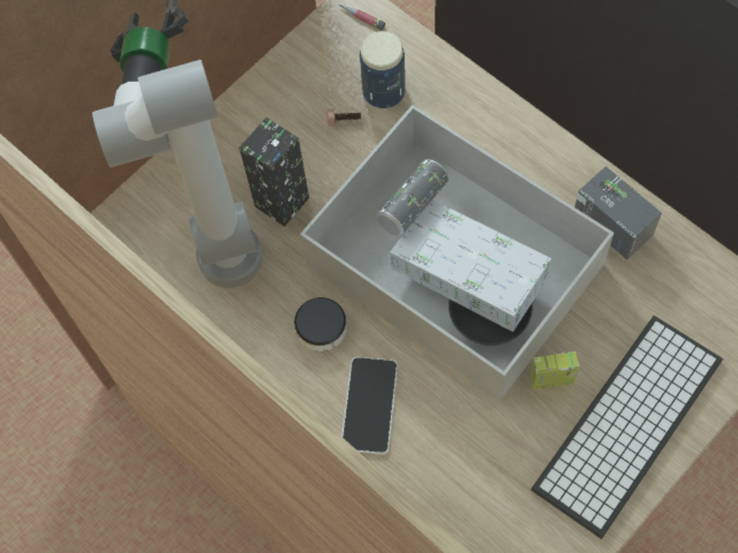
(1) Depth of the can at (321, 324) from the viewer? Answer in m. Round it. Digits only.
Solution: 2.1
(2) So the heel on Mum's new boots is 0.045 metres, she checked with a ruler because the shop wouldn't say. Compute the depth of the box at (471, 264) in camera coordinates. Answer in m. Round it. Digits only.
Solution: 2
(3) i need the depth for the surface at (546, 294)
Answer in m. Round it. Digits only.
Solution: 2.1
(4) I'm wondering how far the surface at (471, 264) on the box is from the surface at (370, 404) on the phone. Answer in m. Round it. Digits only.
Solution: 0.3
